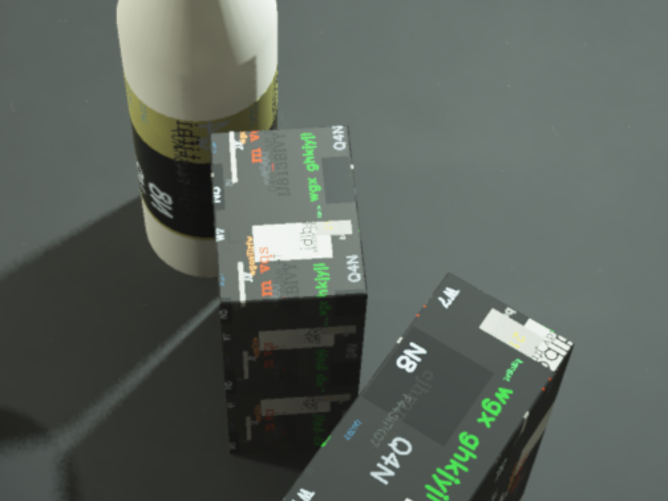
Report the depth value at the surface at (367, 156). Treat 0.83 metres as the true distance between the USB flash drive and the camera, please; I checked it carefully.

~0.928 metres

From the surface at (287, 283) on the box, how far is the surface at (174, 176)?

~0.133 metres

